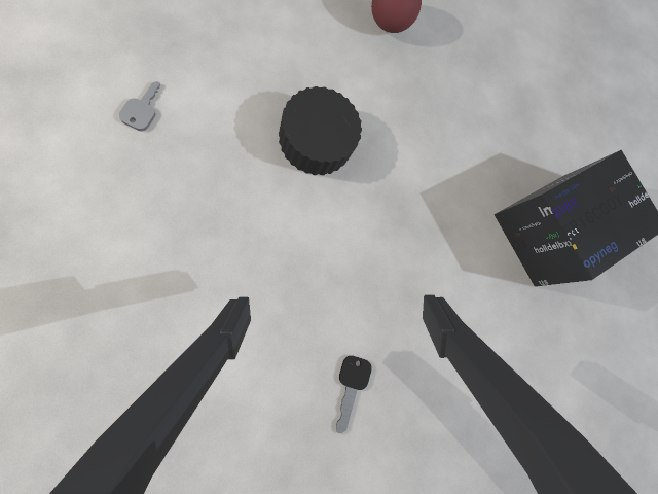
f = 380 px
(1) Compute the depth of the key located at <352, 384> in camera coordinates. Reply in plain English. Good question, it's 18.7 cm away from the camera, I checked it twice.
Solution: The range from the camera to the key located at <352, 384> is 18.7 cm.
